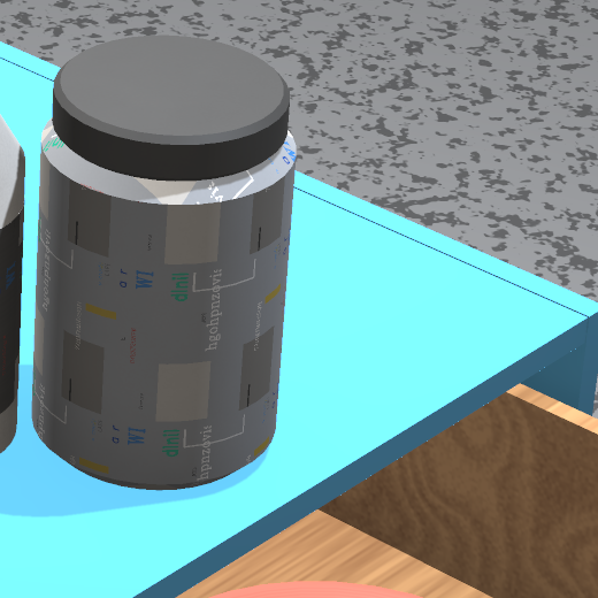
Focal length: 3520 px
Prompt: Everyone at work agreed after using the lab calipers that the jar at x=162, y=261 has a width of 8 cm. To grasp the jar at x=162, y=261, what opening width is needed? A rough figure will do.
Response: 8 cm

